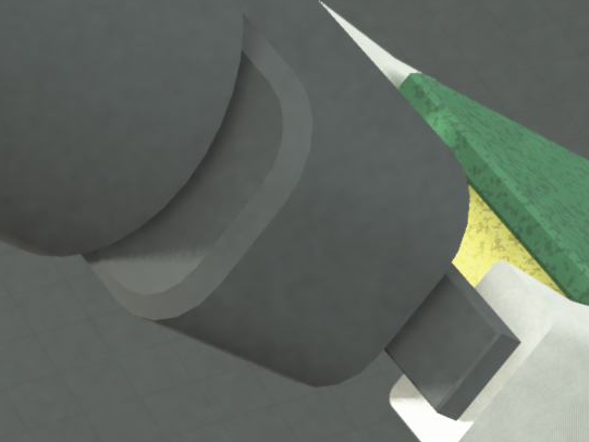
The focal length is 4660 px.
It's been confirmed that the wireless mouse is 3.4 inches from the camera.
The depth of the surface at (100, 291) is 52.2 inches.
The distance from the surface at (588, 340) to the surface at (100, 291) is 23.9 inches.
